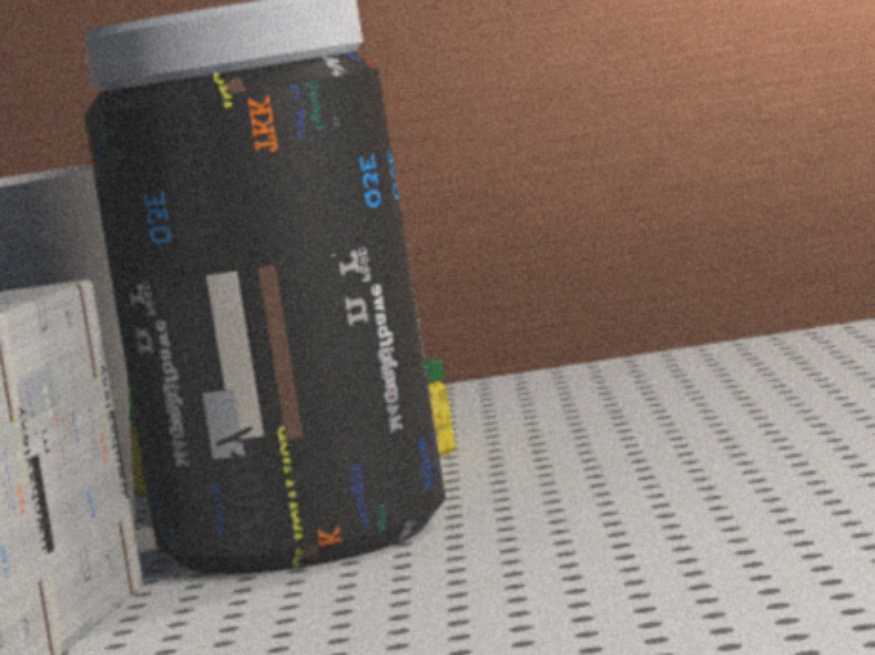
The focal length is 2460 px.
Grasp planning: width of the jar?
7.1 centimeters.
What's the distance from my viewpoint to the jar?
57 centimeters.
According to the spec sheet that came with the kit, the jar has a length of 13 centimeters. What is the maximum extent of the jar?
13 centimeters.
